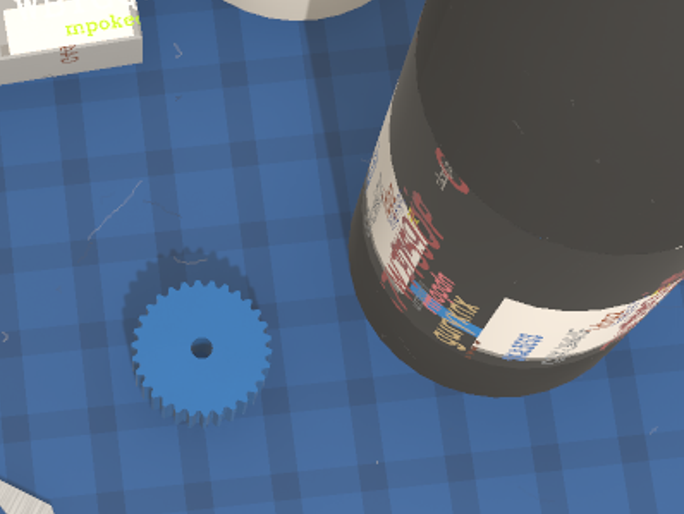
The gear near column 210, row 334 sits 0.574 m from the camera.
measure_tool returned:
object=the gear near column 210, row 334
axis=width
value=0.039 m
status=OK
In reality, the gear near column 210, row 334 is 0.039 m wide.
